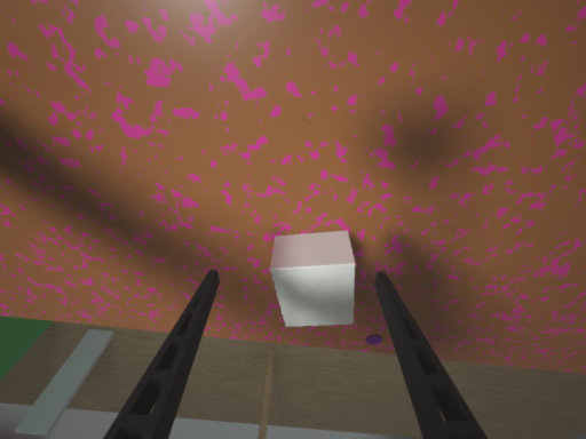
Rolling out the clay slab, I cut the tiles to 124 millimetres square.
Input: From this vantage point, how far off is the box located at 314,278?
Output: 185 millimetres
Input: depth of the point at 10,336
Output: 1583 millimetres
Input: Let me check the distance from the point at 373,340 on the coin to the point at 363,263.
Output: 139 millimetres
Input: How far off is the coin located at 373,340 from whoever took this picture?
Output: 306 millimetres
